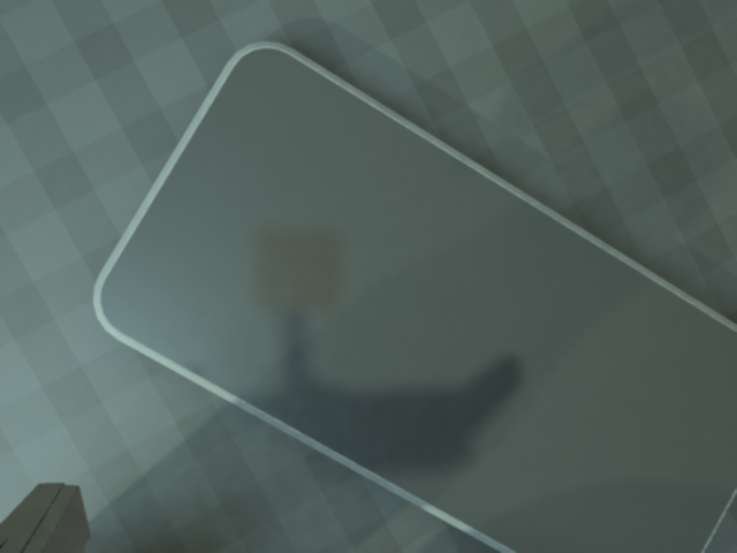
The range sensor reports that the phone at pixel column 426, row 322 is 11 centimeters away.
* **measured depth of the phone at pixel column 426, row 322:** 11 centimeters
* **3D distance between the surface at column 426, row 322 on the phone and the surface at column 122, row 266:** 5 centimeters
